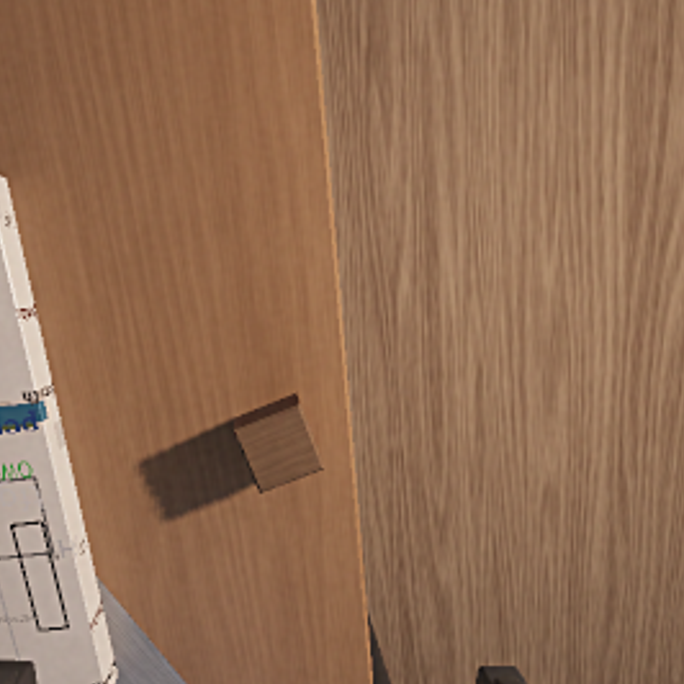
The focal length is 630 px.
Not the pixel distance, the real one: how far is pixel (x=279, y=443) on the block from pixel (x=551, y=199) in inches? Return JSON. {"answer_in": 31.8}
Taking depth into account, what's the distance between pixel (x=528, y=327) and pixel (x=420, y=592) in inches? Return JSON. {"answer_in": 17.8}
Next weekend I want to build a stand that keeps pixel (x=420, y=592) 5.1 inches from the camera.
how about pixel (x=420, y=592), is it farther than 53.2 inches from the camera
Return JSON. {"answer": false}
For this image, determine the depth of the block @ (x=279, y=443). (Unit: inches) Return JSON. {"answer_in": 11}
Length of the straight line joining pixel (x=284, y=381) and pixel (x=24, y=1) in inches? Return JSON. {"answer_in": 7.5}
